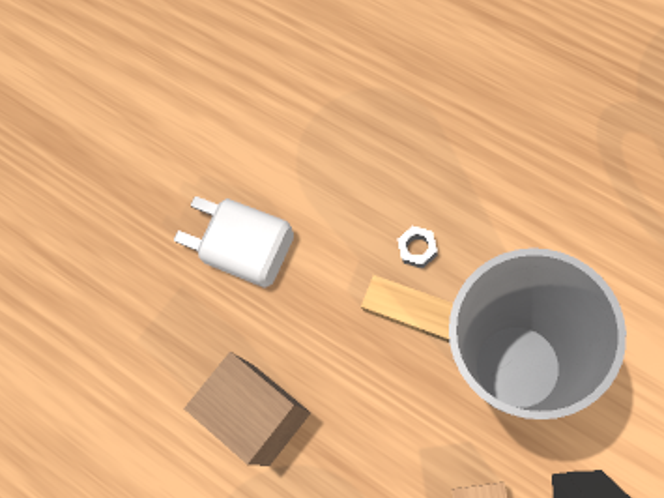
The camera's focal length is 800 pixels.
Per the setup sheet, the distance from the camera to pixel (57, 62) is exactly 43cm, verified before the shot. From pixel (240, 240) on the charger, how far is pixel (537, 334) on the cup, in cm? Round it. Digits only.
14
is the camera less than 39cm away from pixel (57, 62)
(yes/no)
No
